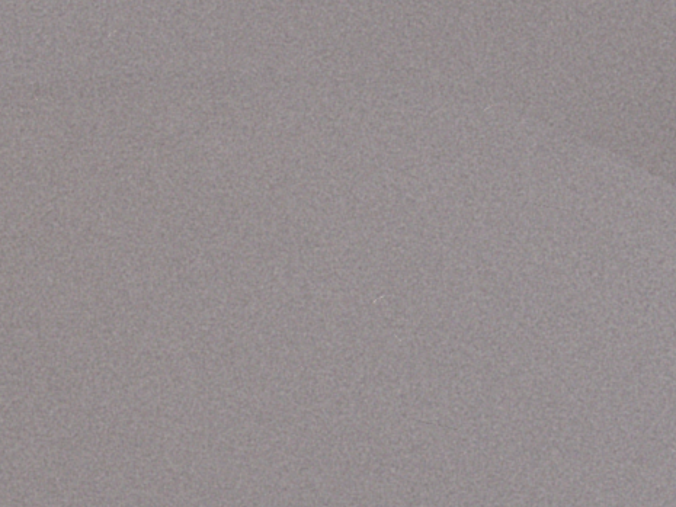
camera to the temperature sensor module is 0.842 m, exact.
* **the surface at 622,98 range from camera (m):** 0.366
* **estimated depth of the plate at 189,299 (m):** 0.325
